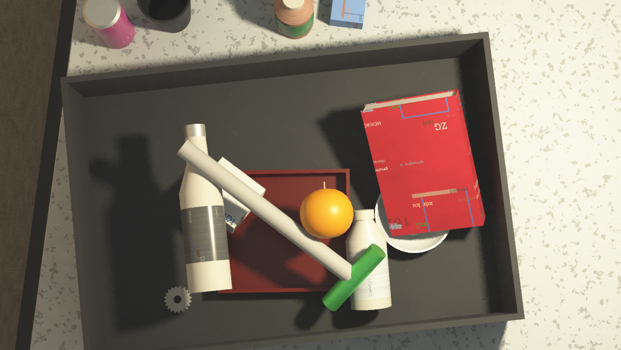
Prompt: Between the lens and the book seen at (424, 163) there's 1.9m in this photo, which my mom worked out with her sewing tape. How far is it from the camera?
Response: The stated value is 1.9m.

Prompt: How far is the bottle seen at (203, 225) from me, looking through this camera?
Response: 1.84m.

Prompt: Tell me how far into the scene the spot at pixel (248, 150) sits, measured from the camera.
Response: The depth is 2.03m.

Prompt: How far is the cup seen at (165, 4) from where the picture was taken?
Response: It's 2.06m away.

